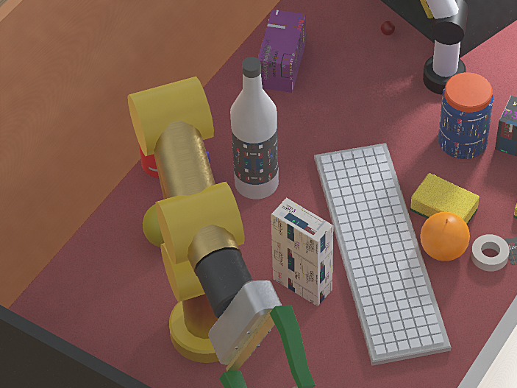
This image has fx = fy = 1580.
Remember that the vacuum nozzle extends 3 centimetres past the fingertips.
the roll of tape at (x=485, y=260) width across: 6 centimetres
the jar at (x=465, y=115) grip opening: 9 centimetres
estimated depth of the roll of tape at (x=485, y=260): 262 centimetres
